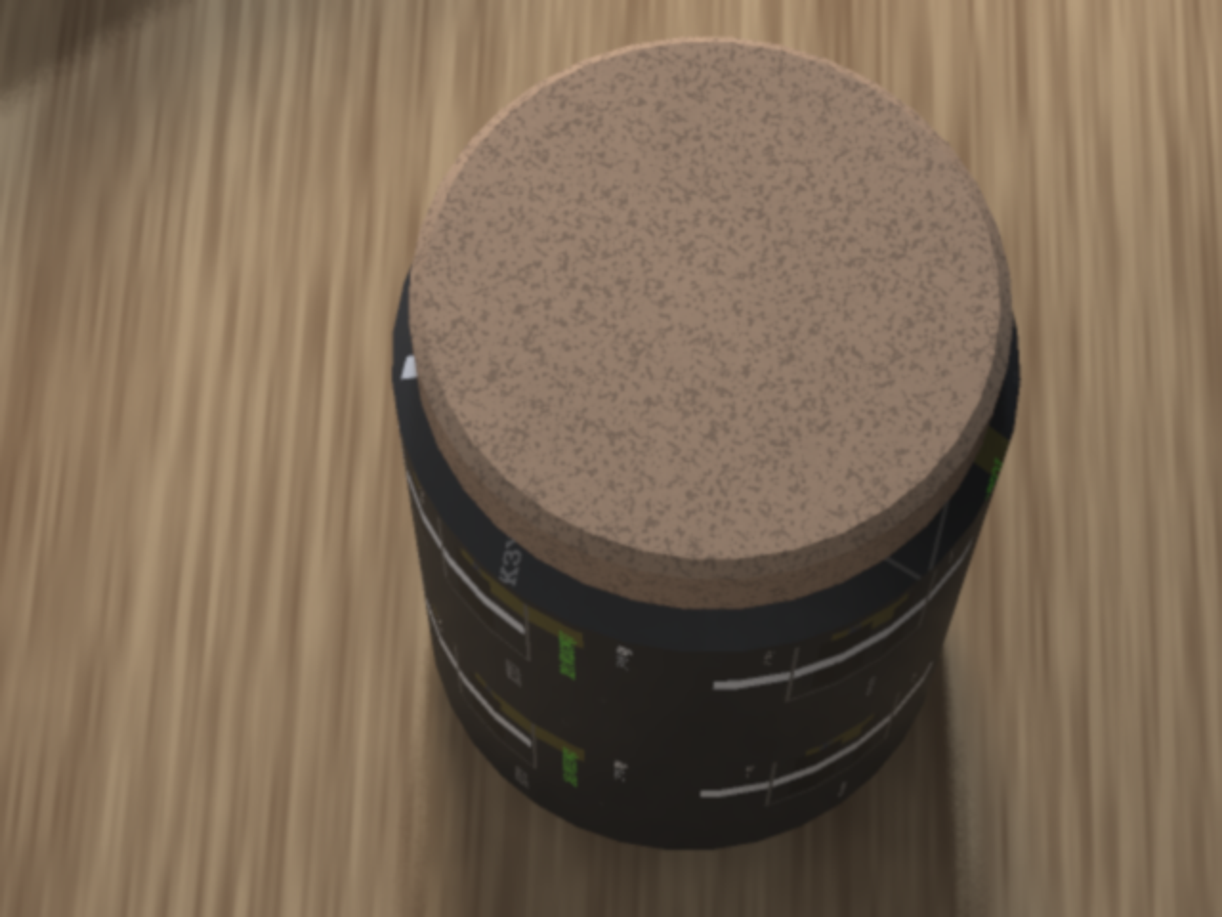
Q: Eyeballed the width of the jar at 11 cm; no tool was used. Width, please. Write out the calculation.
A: Depth ≈ 39.9 cm
Edges: (393, 340), (978, 535)
Apparent size = √((978 - 393)² + (535 - 340)²) = 617 px
Focal length ≈ 2900 px
Real size = depth × apparent size / focal length = 39.9 × 617 / 2900 = 8.5 cm
